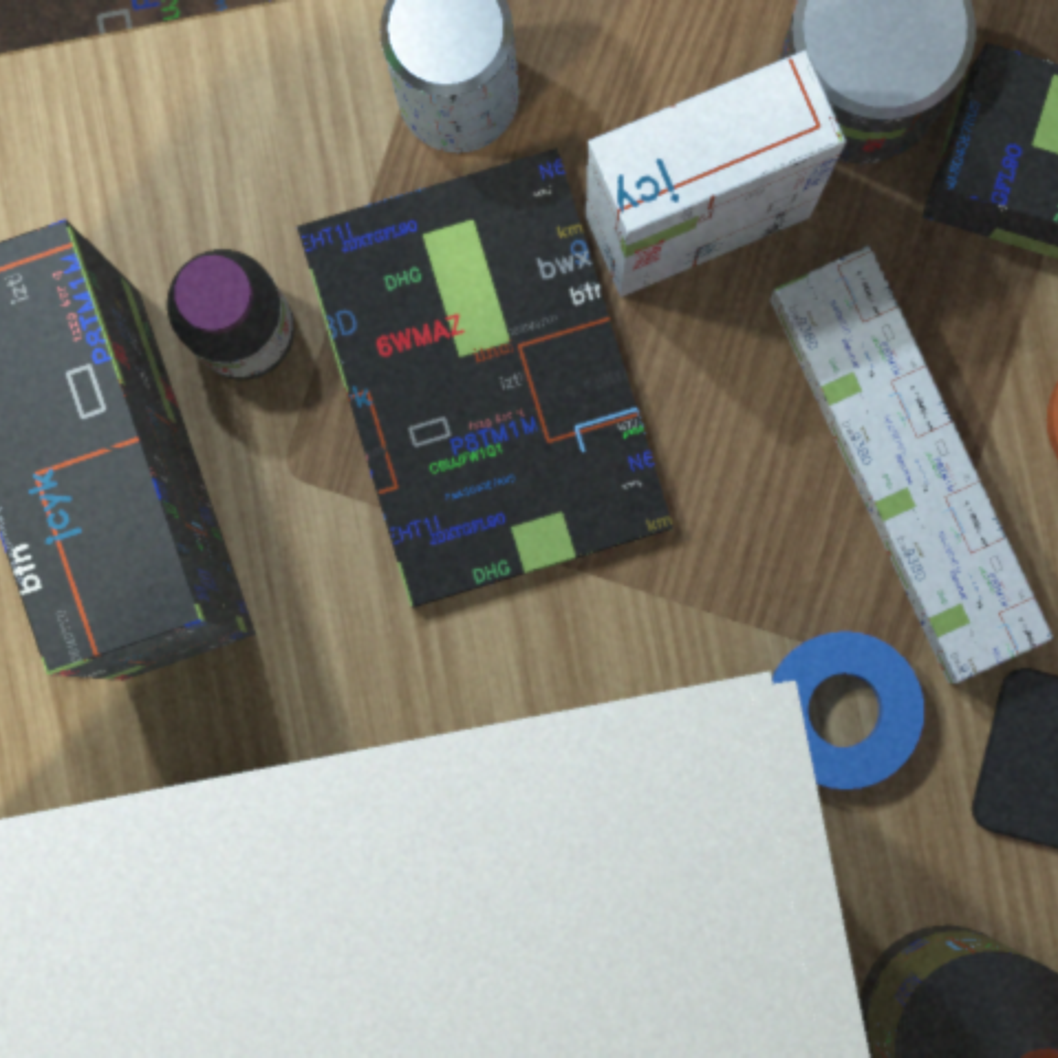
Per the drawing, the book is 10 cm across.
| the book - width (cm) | 10 |
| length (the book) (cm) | 15 |
